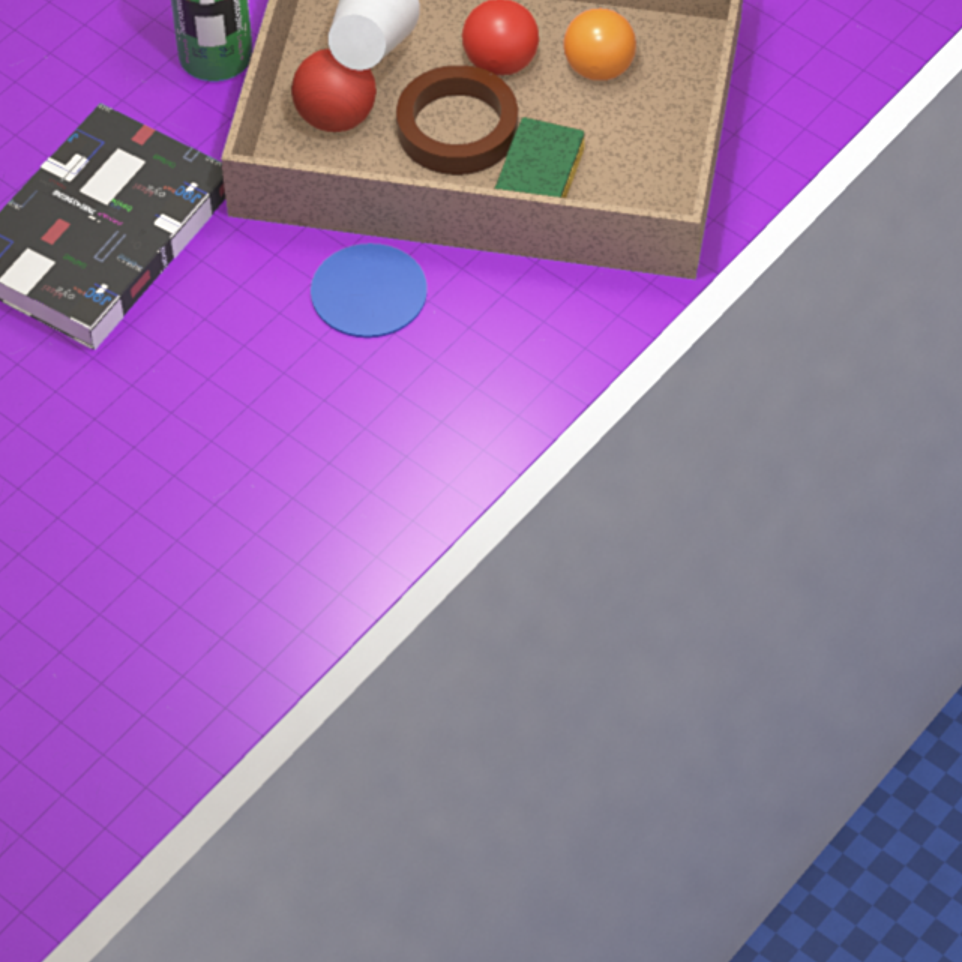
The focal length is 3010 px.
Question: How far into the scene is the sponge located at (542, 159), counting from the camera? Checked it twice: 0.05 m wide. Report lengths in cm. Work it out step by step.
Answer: Actual span: about 5.0 cm (given)
Edges: (508, 152), (577, 168)
Span in the image = sqrt((577 - 508)^2 + (168 - 152)^2) = 71 px
Depth = focal length * actual span / span in the image = 3010 * 5.0 / 71 = 212.0 cm
